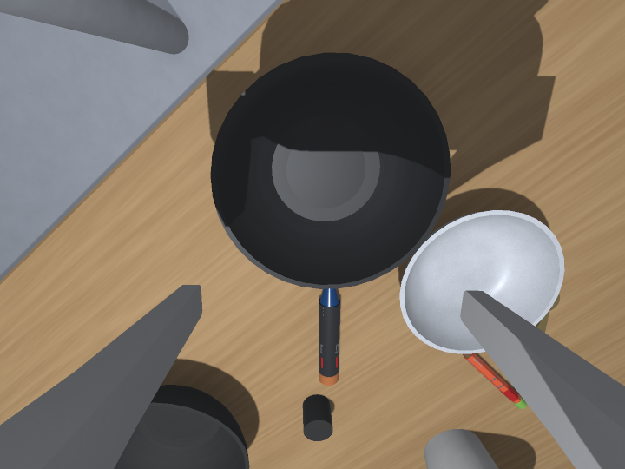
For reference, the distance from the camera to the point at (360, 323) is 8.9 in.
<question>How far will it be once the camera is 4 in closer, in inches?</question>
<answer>Going by the figure you gave, it's 4.9 in.</answer>
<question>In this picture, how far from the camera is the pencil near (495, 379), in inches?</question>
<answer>The camera depth at the pencil near (495, 379) is 9.5 in.</answer>
